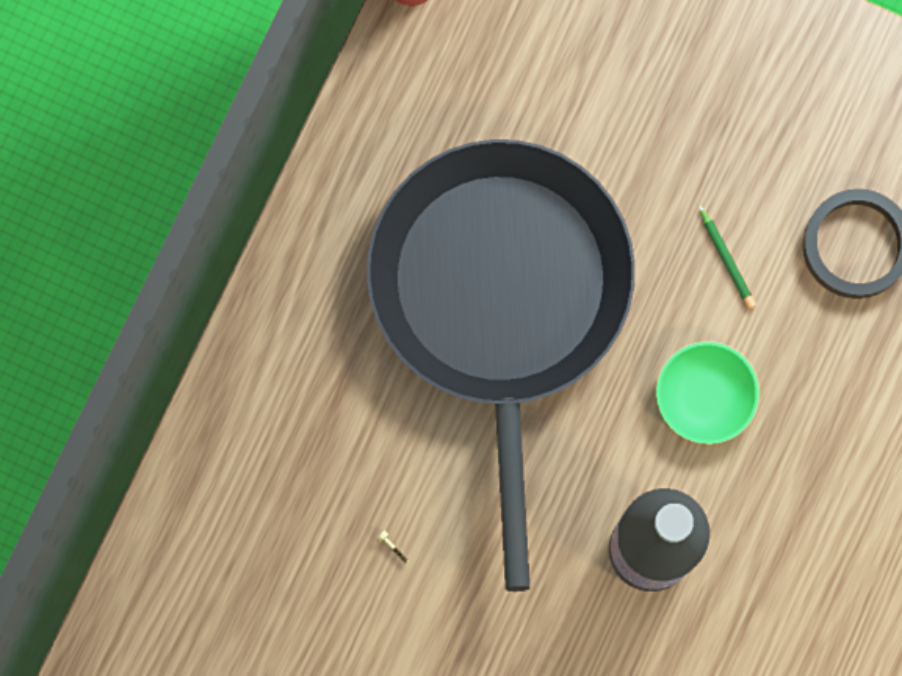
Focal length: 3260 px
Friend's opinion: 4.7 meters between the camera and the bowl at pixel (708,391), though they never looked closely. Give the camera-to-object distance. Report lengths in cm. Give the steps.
True span ≈ 9.0 cm
Endpoints: (658, 391), (758, 391)
Apparent span = 758 - 658 = 100 px
Depth = focal length * true span / apparent span = 3260 * 9.0 / 100 = 293.4 cm
